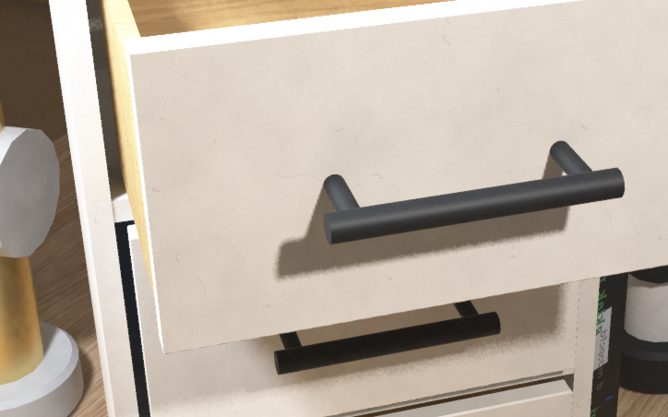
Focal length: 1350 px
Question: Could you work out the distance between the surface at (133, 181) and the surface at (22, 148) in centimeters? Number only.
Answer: 30.3

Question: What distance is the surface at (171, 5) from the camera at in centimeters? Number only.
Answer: 59.7

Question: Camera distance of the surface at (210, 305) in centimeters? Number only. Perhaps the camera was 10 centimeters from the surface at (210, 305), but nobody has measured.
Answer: 49.2

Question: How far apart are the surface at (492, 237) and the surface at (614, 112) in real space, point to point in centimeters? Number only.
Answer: 6.6

